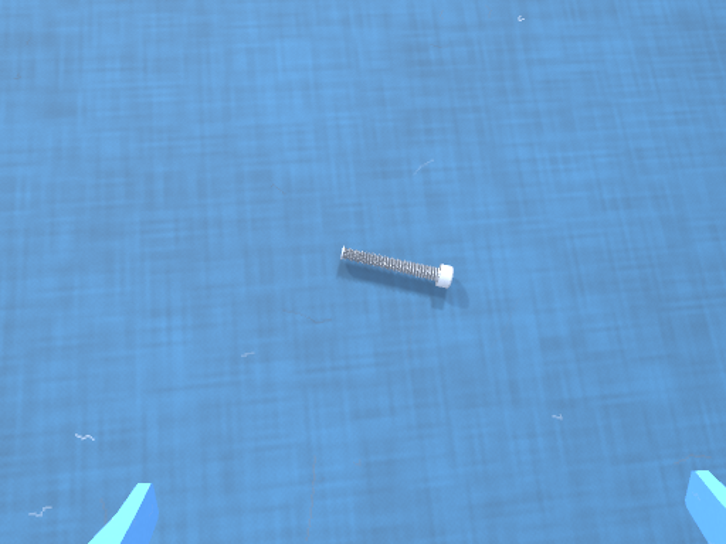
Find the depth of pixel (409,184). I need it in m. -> I'd say 0.226 m.
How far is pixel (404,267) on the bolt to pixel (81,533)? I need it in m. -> Looks like 0.13 m.
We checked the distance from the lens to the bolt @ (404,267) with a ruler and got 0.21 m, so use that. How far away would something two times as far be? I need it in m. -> That comes to 0.42 m.
